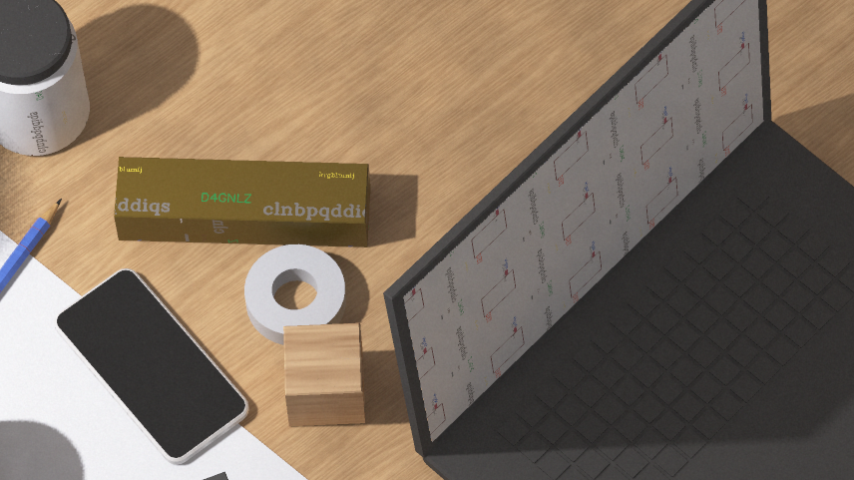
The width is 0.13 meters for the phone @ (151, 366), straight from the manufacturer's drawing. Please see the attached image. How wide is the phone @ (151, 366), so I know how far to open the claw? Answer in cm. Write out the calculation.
Real span ≈ 13.0 cm, as given
There's nothing to calculate: the width is 13.0 cm.
